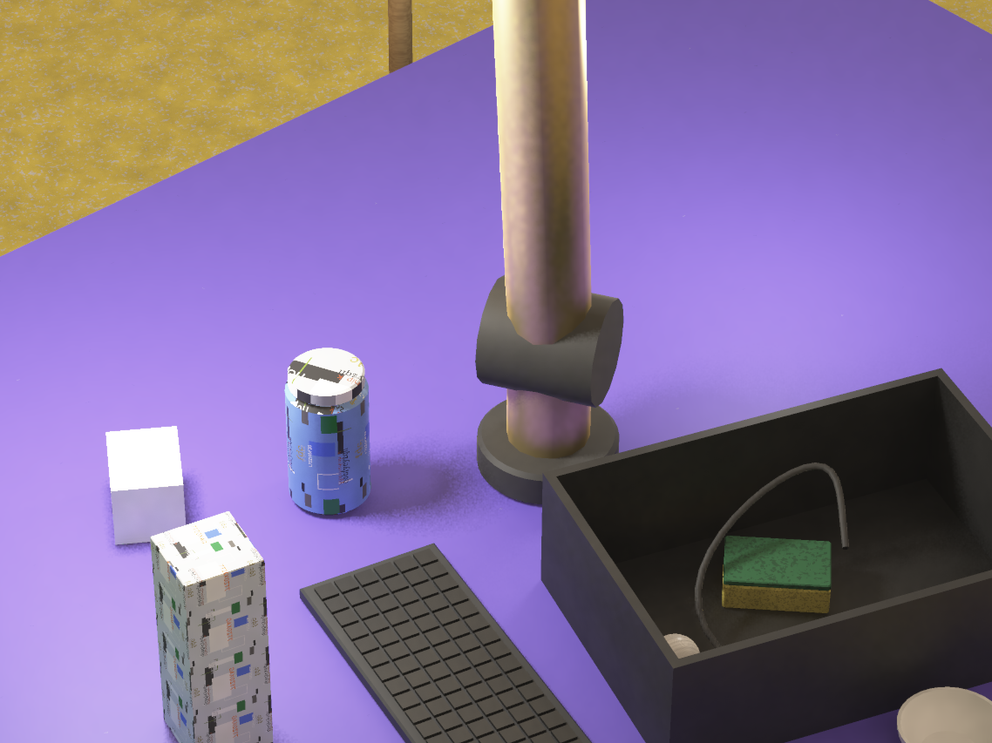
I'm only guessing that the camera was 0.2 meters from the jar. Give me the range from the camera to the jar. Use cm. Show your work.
Physical size ≈ 7.1 cm
Edges: (287, 432), (369, 430)
Size in the image = √((369 - 287)² + (432 - 430)²) = 82 px
Focal length ≈ 3410 px
Distance = focal length · physical size / size in the image = 3410 · 7.1 / 82 = 295.3 cm
